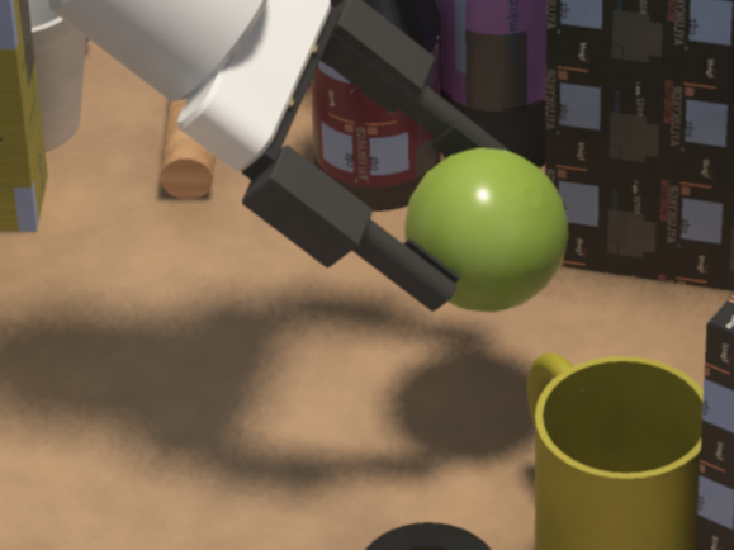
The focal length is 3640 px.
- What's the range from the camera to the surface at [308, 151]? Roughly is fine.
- 6ft
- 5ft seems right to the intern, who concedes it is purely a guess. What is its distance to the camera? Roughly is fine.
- 6ft
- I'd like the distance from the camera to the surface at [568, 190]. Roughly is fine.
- 5ft
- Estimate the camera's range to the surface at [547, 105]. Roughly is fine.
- 5ft
